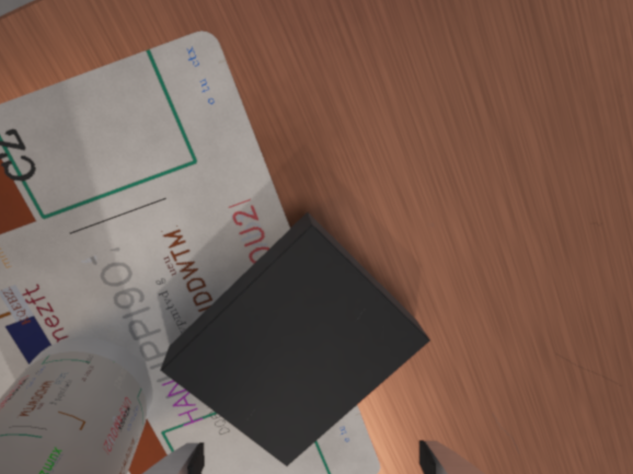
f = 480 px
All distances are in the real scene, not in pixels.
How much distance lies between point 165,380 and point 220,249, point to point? 8.5 cm
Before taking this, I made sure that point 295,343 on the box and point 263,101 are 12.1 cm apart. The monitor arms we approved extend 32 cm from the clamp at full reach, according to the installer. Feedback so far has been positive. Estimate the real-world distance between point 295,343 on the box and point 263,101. 12.1 cm
